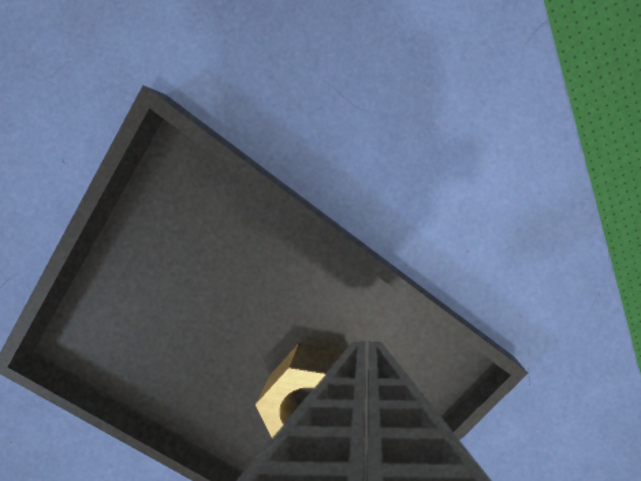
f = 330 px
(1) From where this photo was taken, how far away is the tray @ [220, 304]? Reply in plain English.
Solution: Somewhere near 0.149 m.
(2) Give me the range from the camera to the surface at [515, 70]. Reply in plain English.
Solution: The depth is 0.118 m.
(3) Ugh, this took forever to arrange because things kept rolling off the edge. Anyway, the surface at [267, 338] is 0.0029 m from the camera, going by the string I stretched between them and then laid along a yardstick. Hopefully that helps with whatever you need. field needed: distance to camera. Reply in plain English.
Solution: I think there's been a mix-up: it looks like 0.149 m, not 0.0029 m.
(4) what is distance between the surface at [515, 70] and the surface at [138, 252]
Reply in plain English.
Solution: It's about 0.166 m.
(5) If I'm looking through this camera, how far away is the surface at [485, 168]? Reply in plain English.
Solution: 0.125 m or so.
